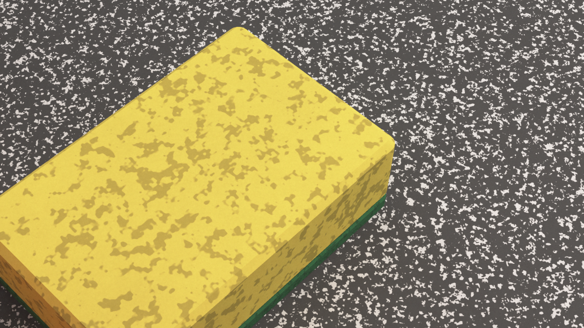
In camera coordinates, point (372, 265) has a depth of 0.285 m.
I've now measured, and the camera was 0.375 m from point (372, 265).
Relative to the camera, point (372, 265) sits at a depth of 0.375 m.
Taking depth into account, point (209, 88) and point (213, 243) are 0.069 m apart.
